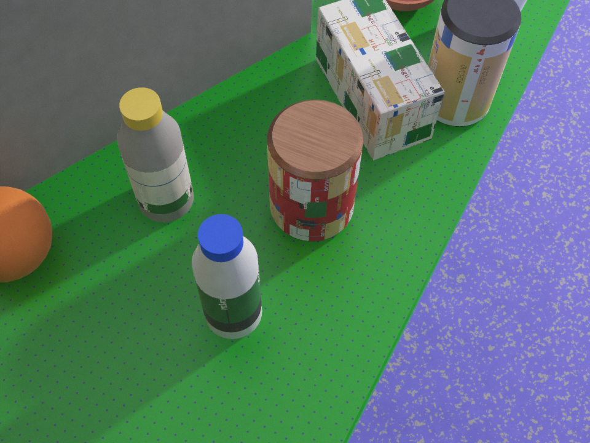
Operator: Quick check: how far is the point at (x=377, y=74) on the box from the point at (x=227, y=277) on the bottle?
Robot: 9.5 inches
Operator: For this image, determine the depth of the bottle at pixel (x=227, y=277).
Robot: 21.4 inches
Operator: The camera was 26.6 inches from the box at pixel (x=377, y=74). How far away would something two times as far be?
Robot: 53.2 inches
